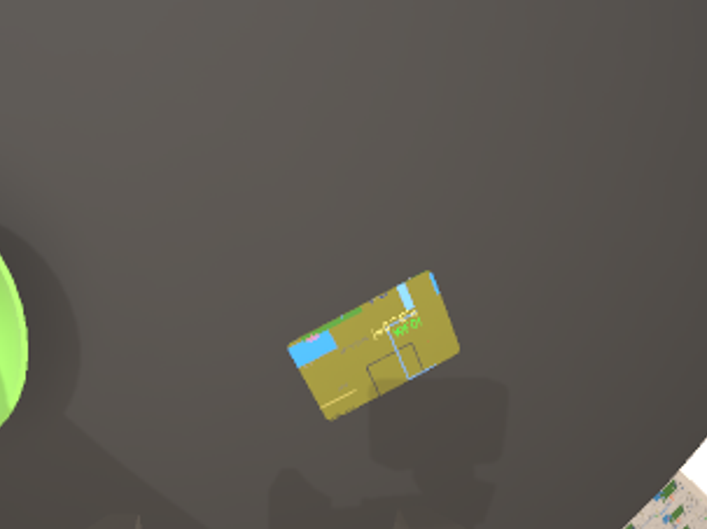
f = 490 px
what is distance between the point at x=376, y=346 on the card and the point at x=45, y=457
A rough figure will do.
20 centimeters.
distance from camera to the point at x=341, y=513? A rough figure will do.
28 centimeters.
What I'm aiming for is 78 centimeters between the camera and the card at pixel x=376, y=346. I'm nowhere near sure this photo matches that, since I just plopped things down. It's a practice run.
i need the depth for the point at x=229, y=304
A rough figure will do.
24 centimeters.
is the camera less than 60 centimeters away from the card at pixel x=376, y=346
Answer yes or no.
Yes.
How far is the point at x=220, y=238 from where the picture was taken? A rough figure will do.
23 centimeters.
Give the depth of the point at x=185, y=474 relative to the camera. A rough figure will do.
25 centimeters.
